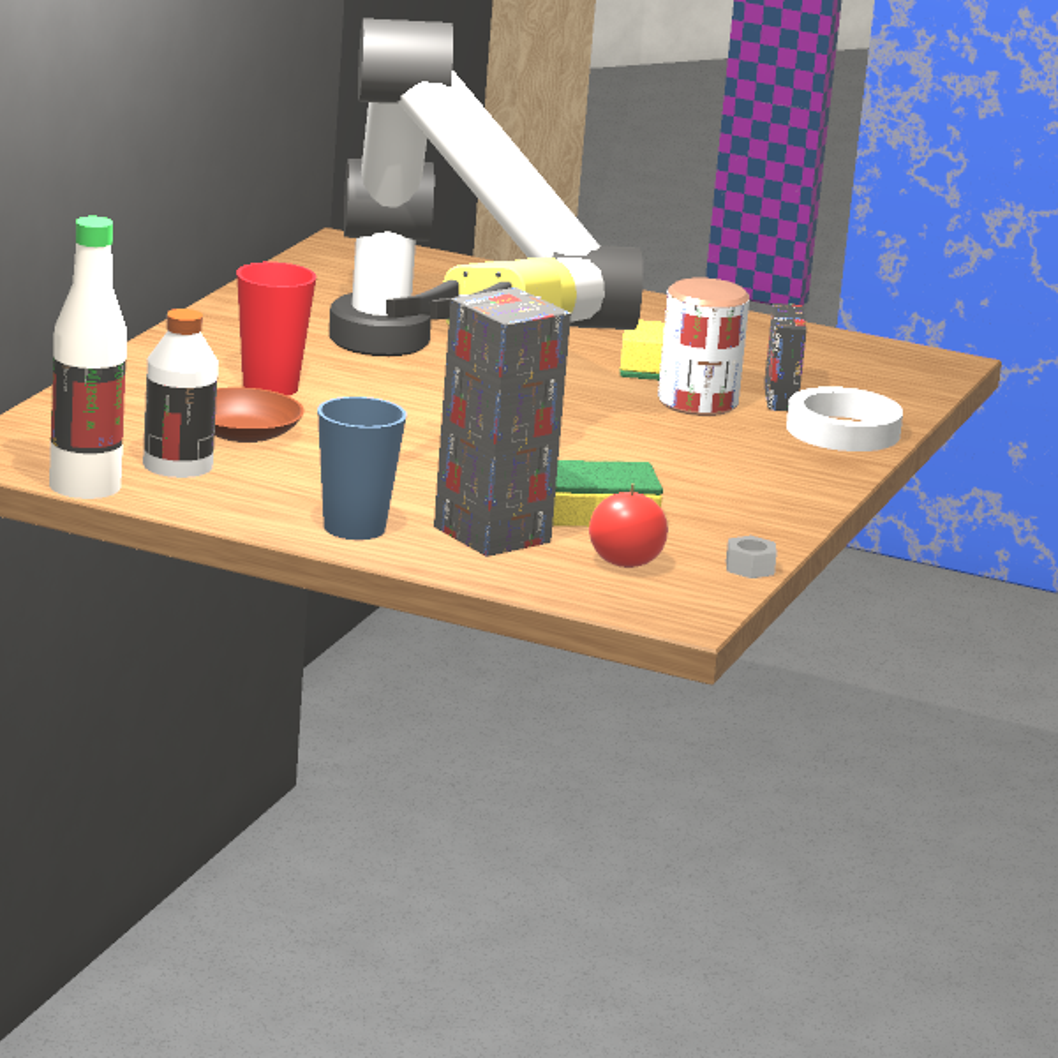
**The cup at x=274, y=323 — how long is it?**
0.12m.

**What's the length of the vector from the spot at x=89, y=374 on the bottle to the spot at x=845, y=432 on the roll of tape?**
0.7m.

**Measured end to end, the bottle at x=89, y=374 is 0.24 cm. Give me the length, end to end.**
Roughly 0.24m. The 0.24 cm figure must have the wrong number or unit.

